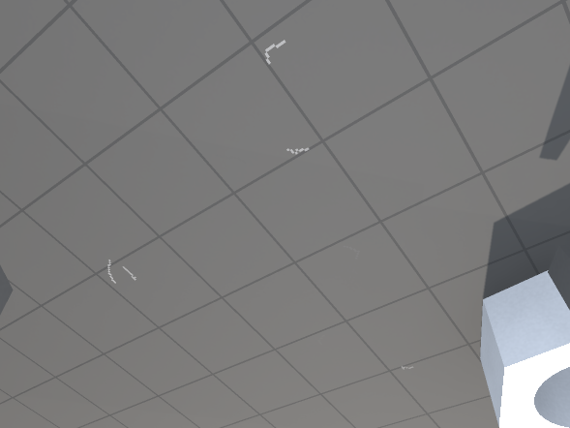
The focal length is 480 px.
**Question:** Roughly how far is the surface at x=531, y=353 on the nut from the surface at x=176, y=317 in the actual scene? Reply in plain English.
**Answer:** Roughly 0.09 m.

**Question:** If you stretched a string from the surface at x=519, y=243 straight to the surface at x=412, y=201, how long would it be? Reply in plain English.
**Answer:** Just about 0.03 m.

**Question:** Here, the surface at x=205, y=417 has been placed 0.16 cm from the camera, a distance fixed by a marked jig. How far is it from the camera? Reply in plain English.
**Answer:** It looks closer to 0.16 m, so I'd double-check that 0.16 cm.

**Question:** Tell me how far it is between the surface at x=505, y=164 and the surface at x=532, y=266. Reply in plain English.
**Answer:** Close to 0.03 m.

